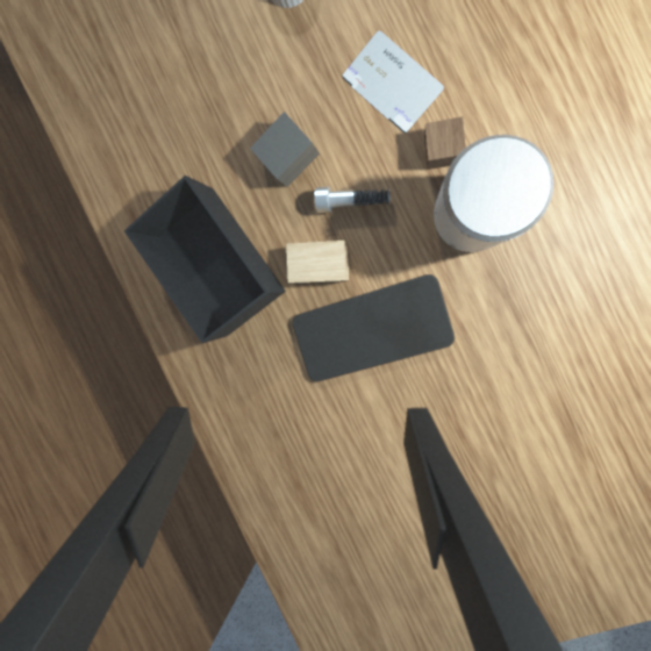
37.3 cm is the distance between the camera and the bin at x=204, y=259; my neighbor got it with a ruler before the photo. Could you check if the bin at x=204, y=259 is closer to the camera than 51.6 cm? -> yes
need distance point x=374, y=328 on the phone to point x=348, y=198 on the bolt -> about 11 cm
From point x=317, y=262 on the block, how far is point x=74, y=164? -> about 26.7 cm
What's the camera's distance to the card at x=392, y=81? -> about 32.6 cm
